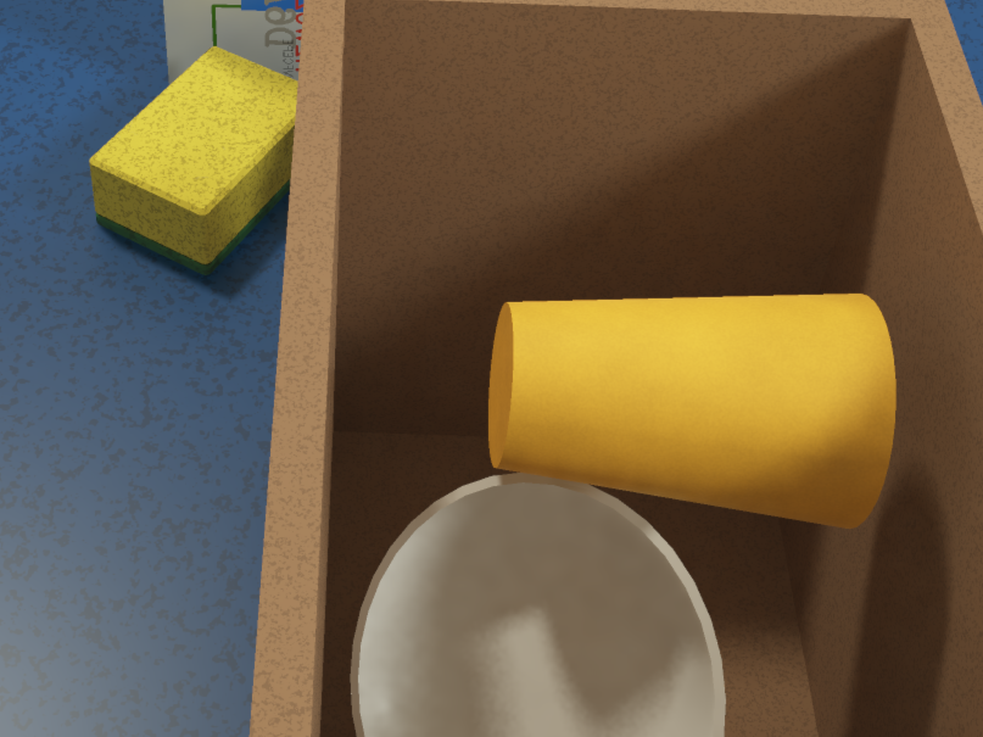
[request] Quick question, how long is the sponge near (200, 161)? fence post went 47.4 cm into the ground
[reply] 10.3 cm
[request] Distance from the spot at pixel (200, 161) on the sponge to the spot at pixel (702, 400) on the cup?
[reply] 33 cm
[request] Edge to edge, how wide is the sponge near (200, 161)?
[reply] 7.1 cm
